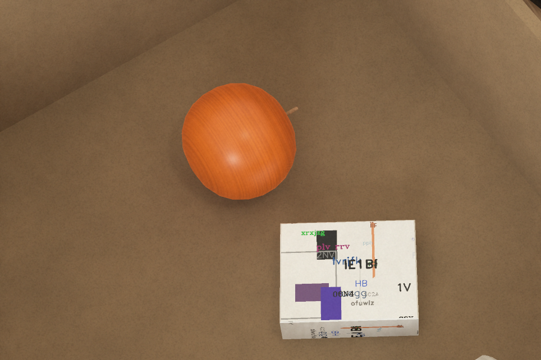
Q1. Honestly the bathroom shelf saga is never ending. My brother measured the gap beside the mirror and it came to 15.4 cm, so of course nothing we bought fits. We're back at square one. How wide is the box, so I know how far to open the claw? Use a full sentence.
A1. The width across the box works out to 8.8 cm.

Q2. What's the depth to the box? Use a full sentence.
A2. The camera sees the box at a depth of 103.8 cm.

